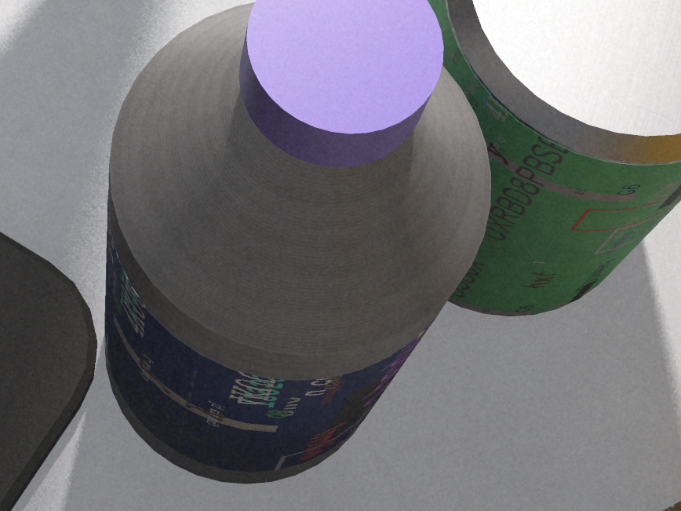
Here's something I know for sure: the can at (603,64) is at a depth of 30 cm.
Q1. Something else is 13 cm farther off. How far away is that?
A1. 43 cm

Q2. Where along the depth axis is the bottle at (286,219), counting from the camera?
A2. about 24.9 cm

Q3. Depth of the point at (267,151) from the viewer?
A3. about 24.4 cm

